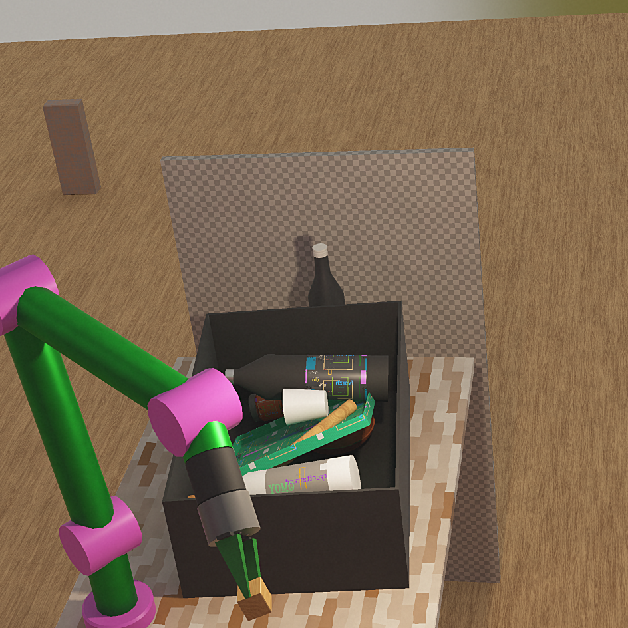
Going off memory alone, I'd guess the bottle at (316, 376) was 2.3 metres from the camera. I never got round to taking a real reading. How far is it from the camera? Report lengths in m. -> About 2.68 metres
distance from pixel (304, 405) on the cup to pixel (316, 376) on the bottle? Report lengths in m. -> About 0.08 metres
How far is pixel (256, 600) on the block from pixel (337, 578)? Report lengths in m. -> About 0.5 metres
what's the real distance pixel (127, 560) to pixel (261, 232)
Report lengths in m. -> About 0.98 metres
